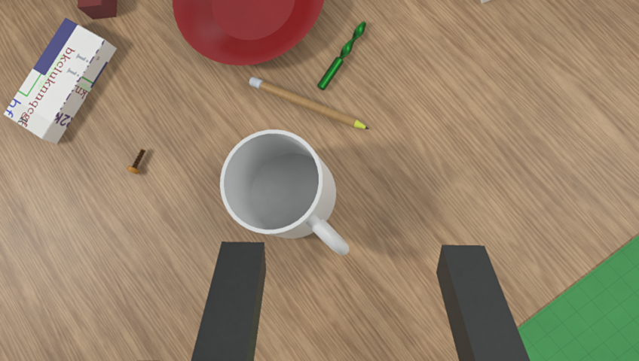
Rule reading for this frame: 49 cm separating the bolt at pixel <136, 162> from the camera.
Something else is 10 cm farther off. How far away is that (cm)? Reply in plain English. That would be 59 cm.
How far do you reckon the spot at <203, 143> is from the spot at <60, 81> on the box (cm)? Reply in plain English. Straight line: 16.1 cm.
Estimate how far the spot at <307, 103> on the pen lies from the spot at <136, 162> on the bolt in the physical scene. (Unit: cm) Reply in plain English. Straight line: 18 cm.
